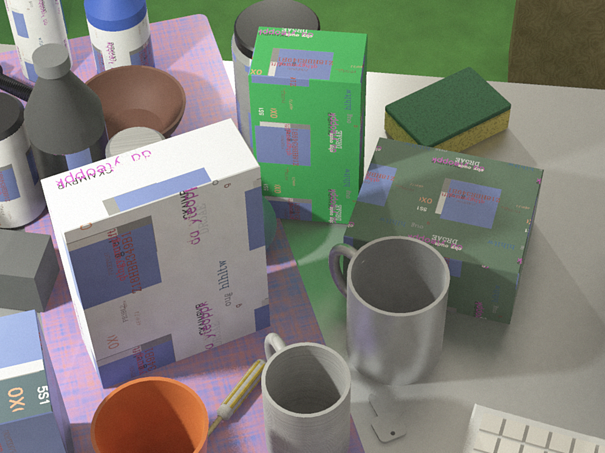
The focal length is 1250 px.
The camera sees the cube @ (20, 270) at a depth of 1083 millimetres.
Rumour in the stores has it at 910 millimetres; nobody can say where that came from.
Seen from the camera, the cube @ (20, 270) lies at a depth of 1083 millimetres.
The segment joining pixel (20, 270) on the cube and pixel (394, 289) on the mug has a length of 326 millimetres.
